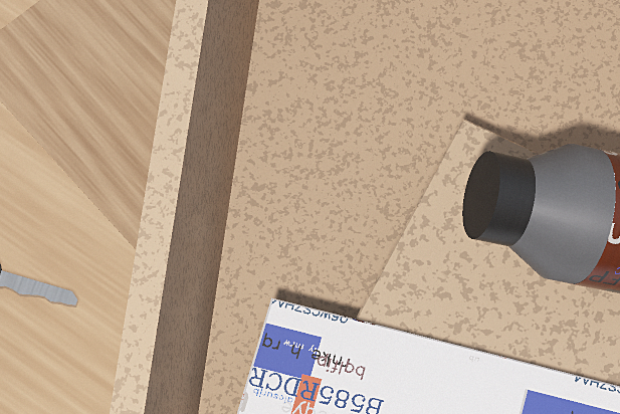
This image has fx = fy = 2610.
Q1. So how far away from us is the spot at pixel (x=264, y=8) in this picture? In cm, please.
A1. Around 99 cm.

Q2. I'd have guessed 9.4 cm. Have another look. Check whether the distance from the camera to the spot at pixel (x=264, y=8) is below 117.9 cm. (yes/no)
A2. Yes.

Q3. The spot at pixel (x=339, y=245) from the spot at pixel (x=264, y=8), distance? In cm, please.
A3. Around 10.1 cm.

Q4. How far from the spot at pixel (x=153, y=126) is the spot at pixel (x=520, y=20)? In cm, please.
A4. Around 14.4 cm.

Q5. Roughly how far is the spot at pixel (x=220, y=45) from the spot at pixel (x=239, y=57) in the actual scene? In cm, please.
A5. Around 7.5 cm.

